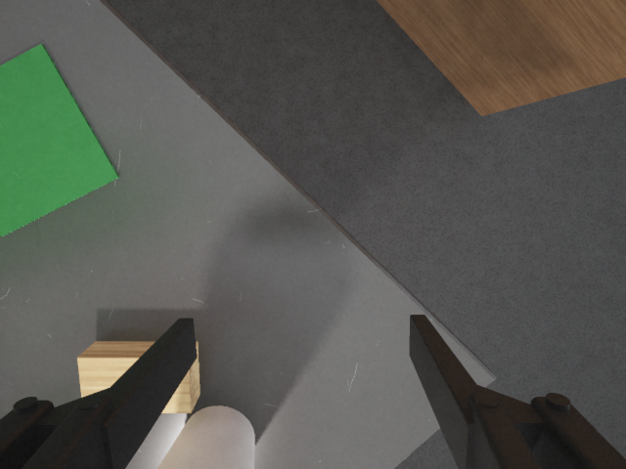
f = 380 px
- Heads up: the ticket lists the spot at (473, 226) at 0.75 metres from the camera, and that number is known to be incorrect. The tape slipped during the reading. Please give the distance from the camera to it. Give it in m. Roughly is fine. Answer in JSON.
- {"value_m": 0.87}
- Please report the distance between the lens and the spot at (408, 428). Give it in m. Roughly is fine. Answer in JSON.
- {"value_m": 0.27}
